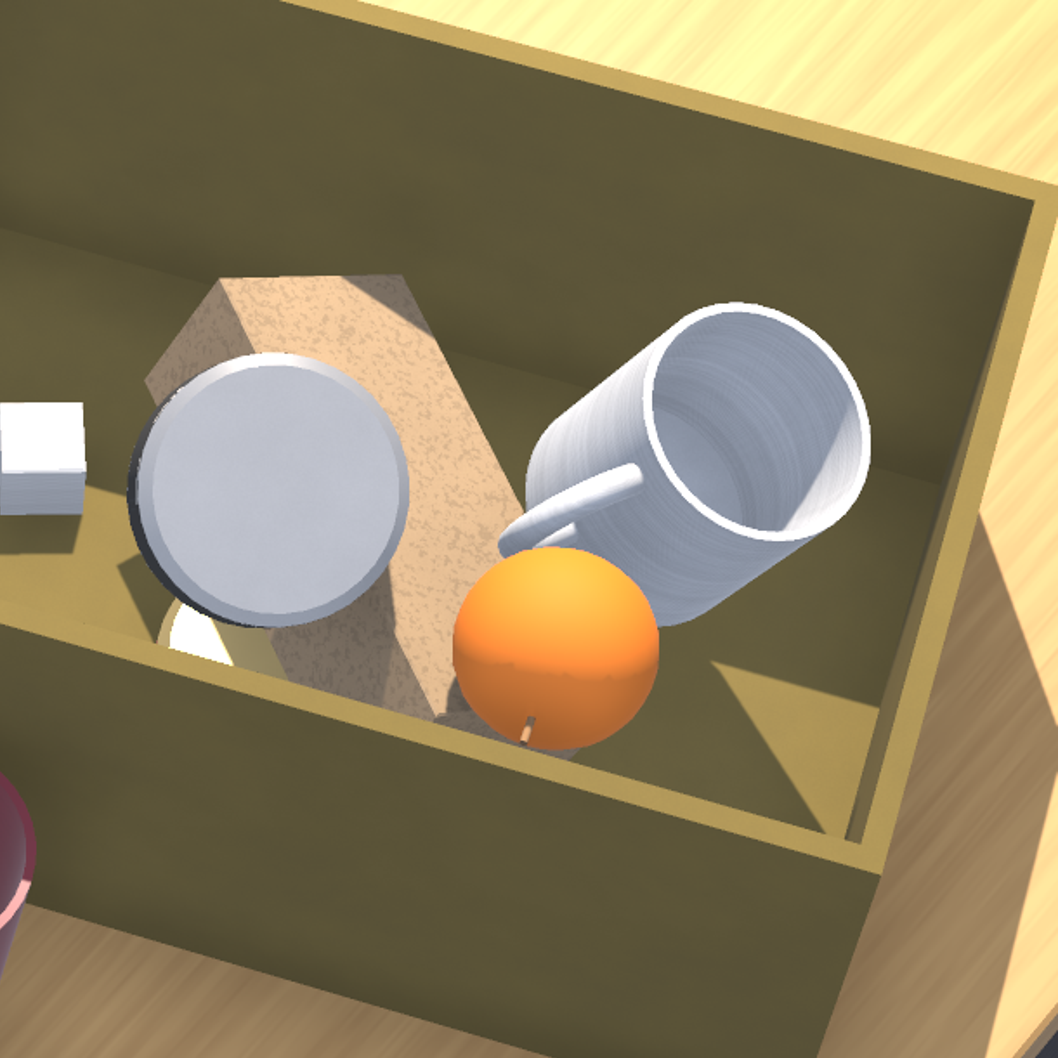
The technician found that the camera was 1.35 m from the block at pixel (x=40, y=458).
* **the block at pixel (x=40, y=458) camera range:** 1.35 m
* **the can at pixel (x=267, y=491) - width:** 0.06 m
